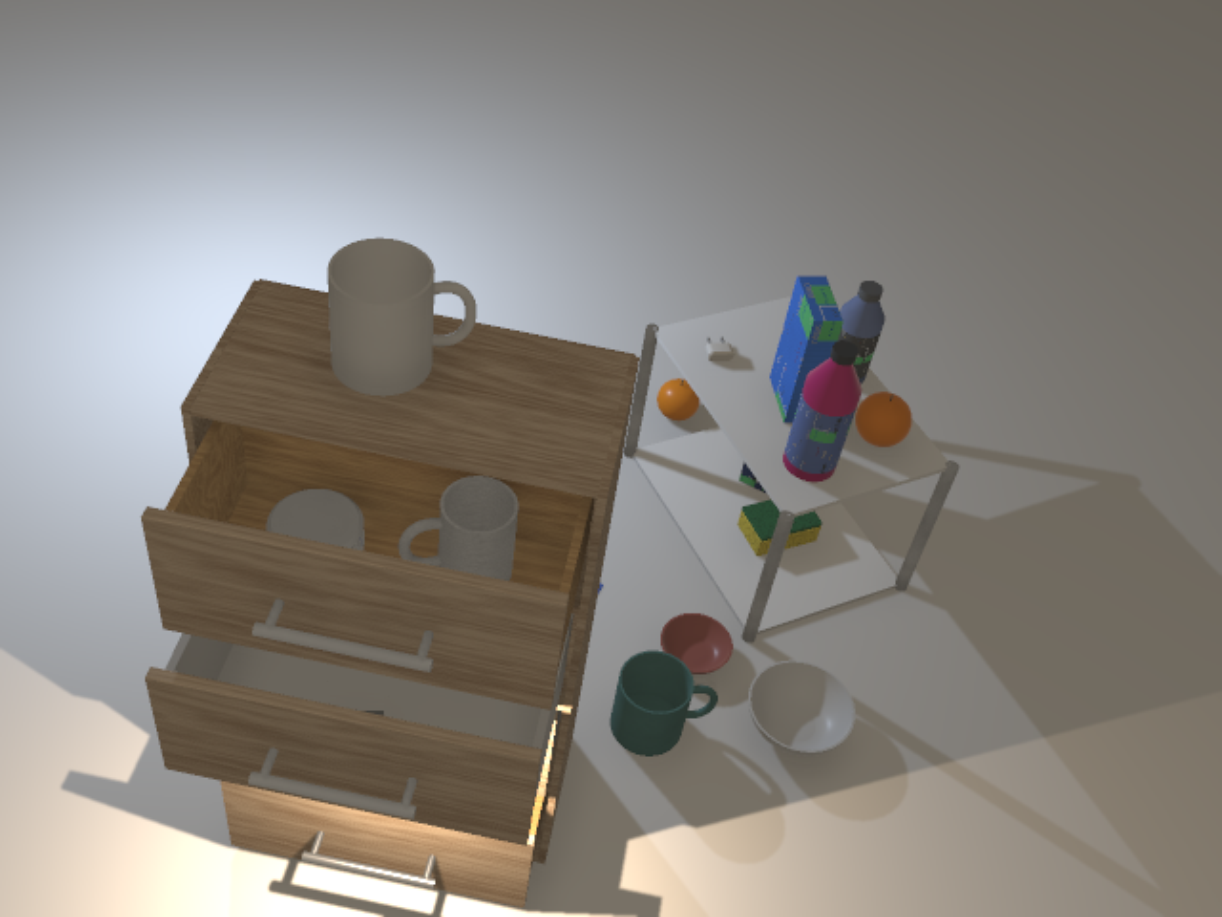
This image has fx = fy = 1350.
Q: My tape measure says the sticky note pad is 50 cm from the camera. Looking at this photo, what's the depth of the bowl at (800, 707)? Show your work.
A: Physical size ≈ 13.3 cm
Opposite edges: (749, 708), (854, 708)
Apparent size = 854 - 749 = 105 px
Depth = focal length * physical size / apparent size = 1350 * 13.3 / 105 = 171.0 cm
